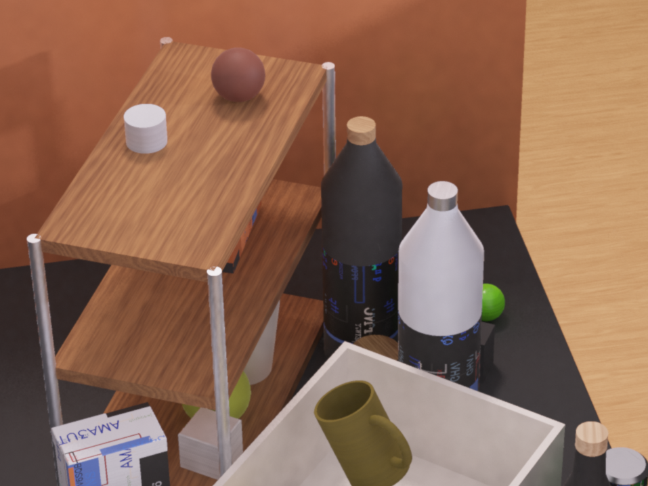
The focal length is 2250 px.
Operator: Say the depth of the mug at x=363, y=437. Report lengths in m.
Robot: 2.23
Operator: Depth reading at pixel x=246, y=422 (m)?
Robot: 2.44
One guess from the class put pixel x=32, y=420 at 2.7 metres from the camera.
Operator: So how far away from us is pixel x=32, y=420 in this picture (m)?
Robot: 2.47
